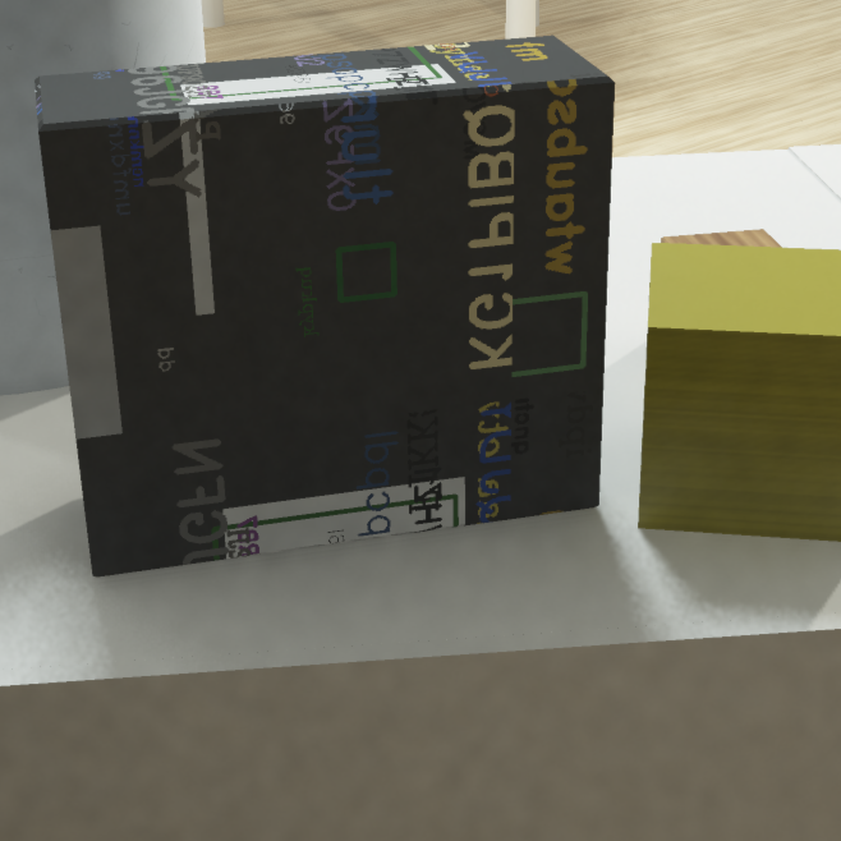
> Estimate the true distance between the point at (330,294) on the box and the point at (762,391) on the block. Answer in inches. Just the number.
2.7
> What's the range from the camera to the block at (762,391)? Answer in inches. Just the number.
9.7
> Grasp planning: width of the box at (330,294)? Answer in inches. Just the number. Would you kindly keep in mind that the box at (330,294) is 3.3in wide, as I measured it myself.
3.3
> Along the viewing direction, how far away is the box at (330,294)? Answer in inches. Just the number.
9.3
